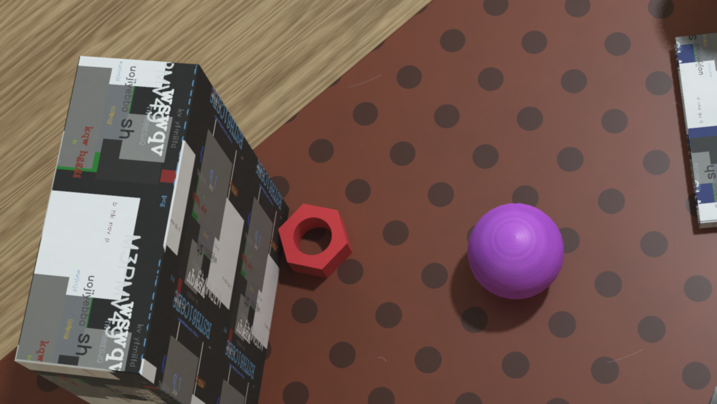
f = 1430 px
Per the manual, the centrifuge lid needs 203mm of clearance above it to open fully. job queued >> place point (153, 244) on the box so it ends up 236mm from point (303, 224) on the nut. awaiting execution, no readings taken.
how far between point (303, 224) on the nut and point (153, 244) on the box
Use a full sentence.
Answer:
Measured point to point, point (303, 224) on the nut and point (153, 244) on the box are 229mm apart.
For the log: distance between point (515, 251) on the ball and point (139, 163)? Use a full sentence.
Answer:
In the real scene, point (515, 251) on the ball and point (139, 163) are separated by 242mm, point to point.
